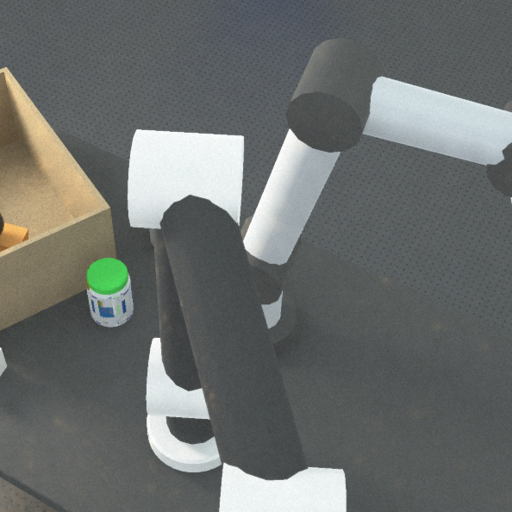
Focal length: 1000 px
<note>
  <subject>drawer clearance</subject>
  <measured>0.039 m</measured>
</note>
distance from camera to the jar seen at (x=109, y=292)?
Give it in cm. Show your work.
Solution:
Real span ≈ 6.6 cm
Endpoints: (88, 294), (131, 289)
Span in the image = √((131 - 88)² + (294 - 289)²) = 43 px
Depth = focal length × real span / span in the image = 1000 × 6.6 / 43 = 153.5 cm
